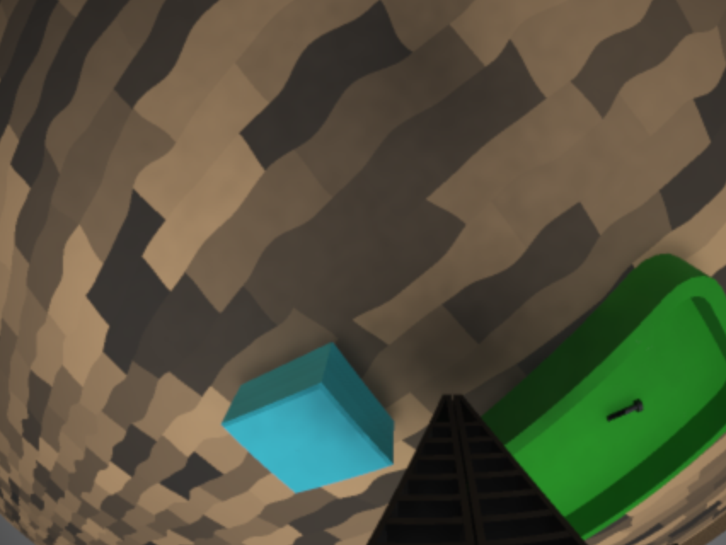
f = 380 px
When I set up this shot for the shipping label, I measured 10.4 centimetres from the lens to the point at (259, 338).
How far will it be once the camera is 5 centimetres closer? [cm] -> 5.4 centimetres
